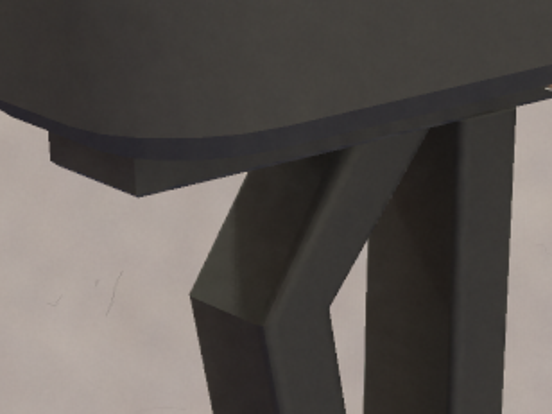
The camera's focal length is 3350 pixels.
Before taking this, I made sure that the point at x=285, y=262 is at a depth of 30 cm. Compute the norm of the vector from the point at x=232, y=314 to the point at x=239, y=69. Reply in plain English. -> The Euclidean distance from the point at x=232, y=314 to the point at x=239, y=69 measures 3.5 cm.
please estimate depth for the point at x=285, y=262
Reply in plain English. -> The depth of the point at x=285, y=262 is 30 cm.
